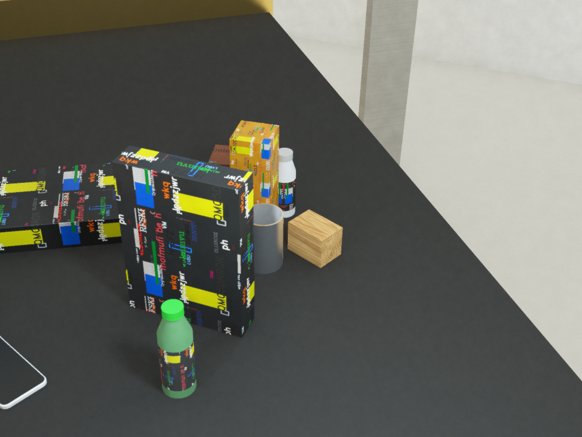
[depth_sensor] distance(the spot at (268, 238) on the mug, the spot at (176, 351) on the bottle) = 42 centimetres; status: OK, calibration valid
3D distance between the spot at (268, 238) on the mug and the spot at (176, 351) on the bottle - 42 centimetres
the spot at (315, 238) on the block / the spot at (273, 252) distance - 10 centimetres
